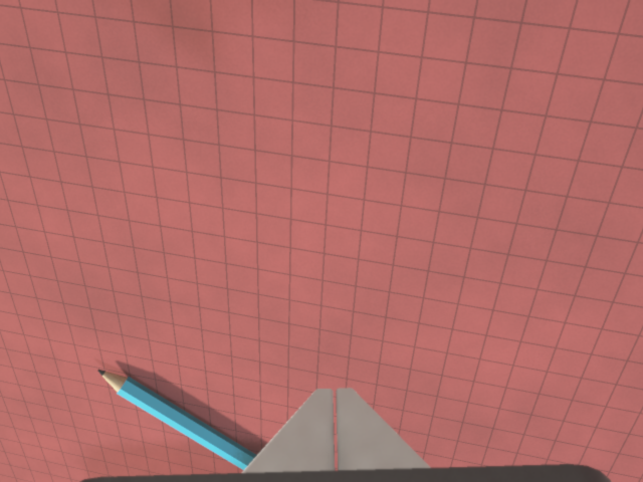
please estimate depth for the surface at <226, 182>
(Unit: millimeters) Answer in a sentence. The surface at <226, 182> sits 252 mm from the camera.
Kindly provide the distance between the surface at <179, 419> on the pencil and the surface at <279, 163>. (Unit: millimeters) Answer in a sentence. The vector from the surface at <179, 419> on the pencil to the surface at <279, 163> has a length of 168 mm.
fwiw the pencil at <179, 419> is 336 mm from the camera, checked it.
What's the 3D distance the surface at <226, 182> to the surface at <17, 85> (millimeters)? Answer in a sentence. A straight line from the surface at <226, 182> to the surface at <17, 85> would be 89 mm long.
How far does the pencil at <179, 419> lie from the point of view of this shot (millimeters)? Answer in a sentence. The camera sees the pencil at <179, 419> at a depth of 336 mm.
